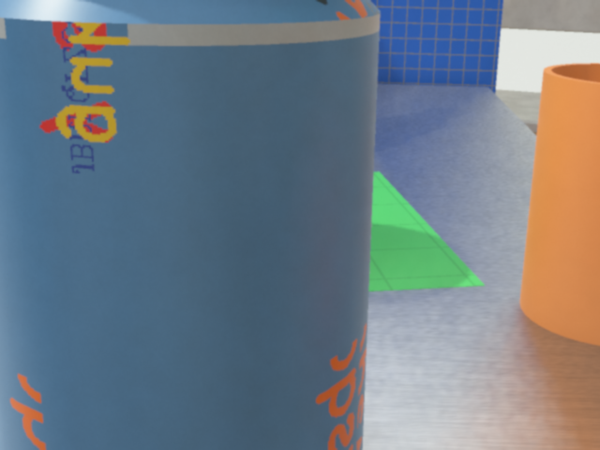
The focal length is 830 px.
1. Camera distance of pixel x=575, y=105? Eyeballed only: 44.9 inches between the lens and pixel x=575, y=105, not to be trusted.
11.9 inches
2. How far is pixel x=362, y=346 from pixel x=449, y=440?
3.8 inches
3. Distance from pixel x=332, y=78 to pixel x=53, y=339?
2.6 inches
